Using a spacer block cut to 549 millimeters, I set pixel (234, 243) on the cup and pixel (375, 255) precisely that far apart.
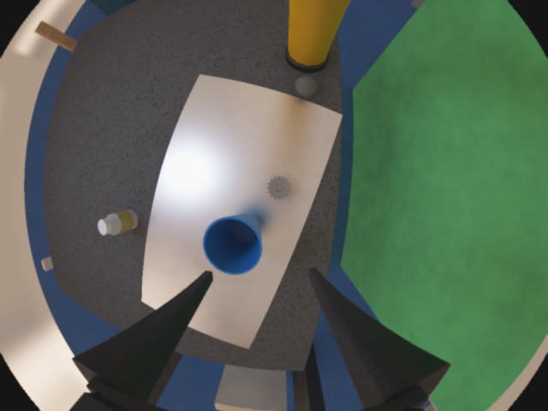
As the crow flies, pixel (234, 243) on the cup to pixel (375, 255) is 549 millimeters.
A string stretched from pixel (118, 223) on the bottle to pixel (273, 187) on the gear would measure 249 millimeters.
